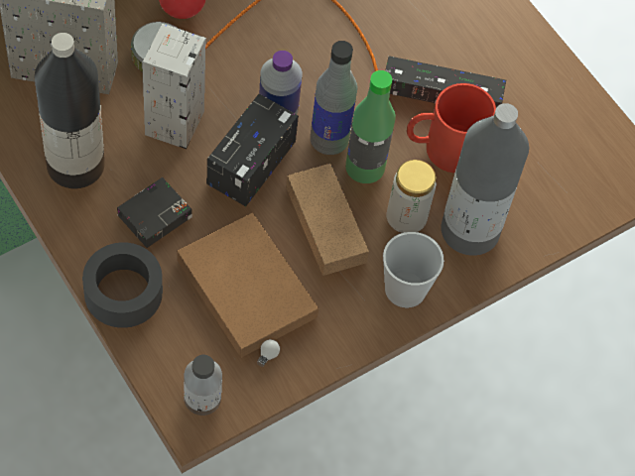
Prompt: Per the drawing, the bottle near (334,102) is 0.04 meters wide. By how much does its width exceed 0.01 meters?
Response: It works out to 0.03 meters.

